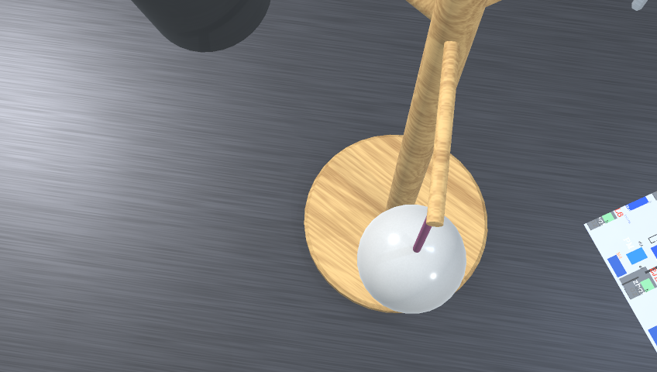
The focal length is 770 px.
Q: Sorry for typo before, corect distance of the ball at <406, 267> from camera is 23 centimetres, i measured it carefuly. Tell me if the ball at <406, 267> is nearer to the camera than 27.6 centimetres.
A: Yep
